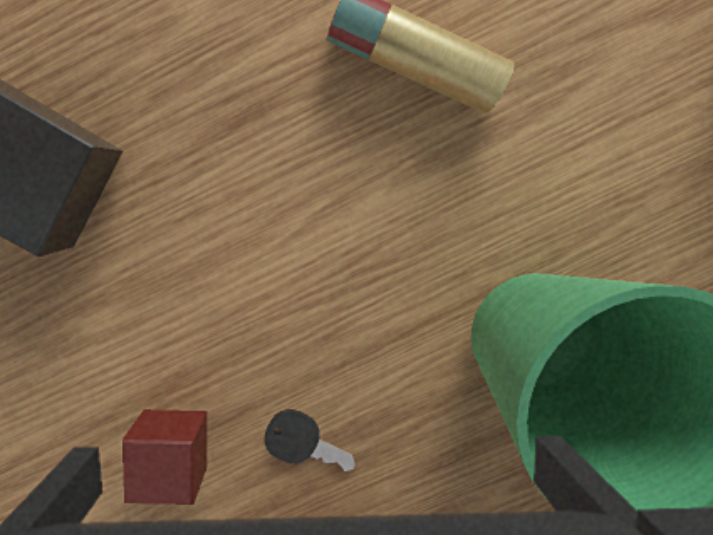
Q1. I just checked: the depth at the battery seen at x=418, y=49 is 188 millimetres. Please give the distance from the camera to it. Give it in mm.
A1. 188 mm.

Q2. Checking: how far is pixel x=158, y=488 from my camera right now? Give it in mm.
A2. 200 mm.

